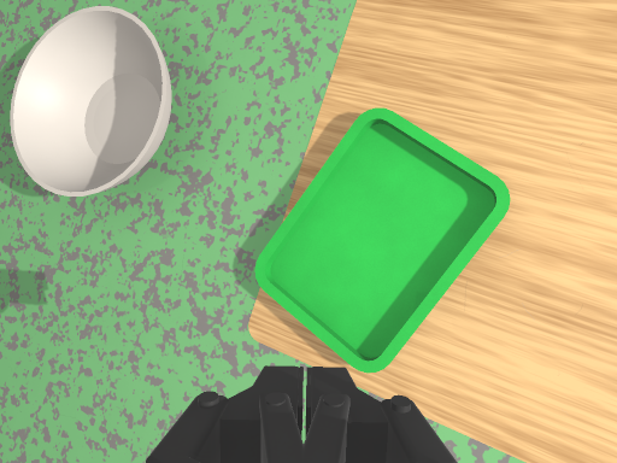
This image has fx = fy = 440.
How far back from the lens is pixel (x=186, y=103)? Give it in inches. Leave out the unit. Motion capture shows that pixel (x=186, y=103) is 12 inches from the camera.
12
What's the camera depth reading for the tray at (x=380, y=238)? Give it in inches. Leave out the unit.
9.9
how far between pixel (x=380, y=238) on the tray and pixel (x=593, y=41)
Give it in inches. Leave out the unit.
6
